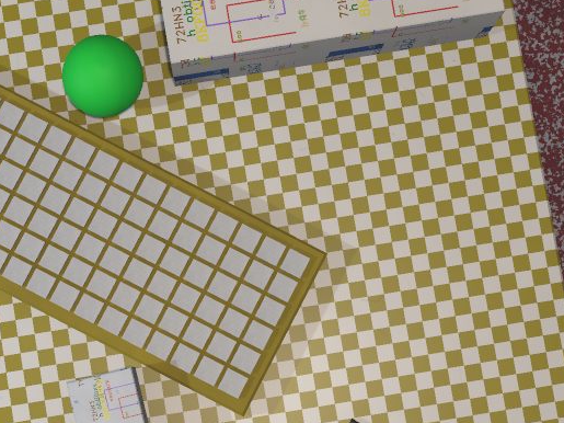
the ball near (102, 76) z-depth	77.8cm.
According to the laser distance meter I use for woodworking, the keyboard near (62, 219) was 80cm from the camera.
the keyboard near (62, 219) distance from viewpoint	80cm.
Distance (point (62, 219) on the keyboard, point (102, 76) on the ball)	10.5cm.
